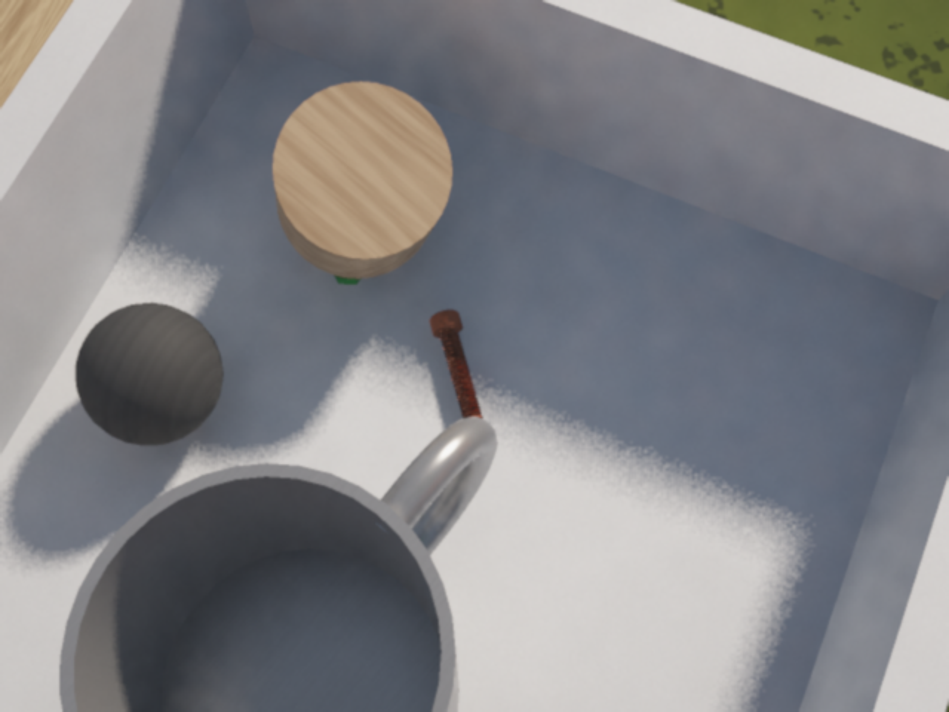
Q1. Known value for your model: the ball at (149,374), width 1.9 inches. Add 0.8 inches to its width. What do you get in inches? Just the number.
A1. 2.7

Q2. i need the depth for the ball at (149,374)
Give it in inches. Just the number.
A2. 15.8

